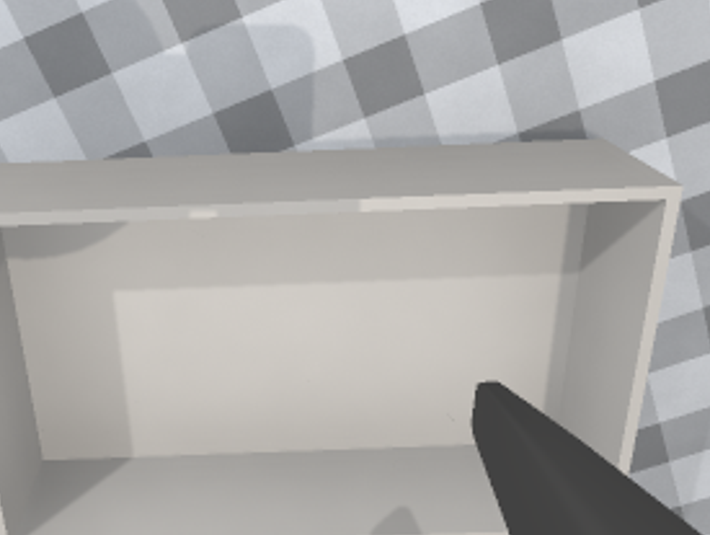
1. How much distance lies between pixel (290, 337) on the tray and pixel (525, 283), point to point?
7.6 centimeters
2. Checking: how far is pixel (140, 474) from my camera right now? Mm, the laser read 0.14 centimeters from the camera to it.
I think there's been a mix-up: it looks like 23.6 centimeters, not 0.14 centimeters.
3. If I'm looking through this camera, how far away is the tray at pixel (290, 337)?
22.9 centimeters
